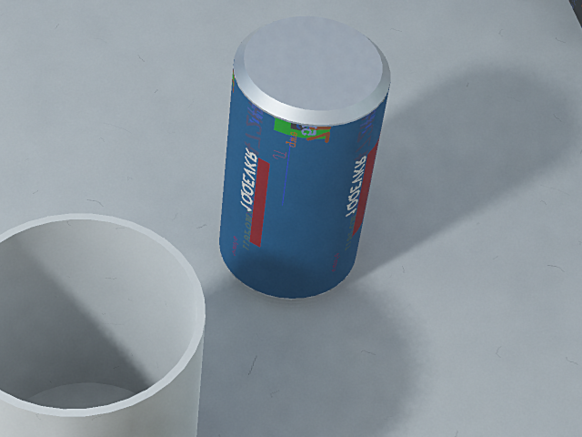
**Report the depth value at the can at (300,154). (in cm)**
About 56.7 cm

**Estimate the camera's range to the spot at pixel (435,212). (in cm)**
About 68.9 cm

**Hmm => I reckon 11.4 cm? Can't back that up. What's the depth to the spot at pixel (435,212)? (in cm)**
About 68.9 cm

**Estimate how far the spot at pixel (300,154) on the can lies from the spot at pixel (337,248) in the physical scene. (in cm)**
About 7 cm

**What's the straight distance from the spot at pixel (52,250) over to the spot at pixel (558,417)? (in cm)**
About 24 cm

